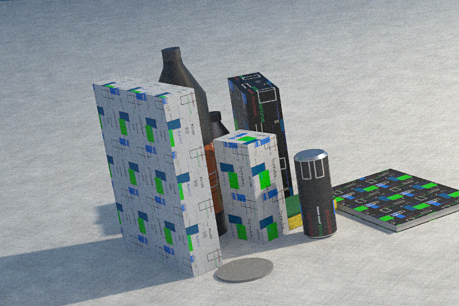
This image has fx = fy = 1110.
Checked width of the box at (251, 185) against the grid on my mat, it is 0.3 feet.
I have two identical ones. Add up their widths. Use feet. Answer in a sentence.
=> Going by the figure you gave, it's 0.6 feet.
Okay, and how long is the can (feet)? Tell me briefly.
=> 0.4 feet.
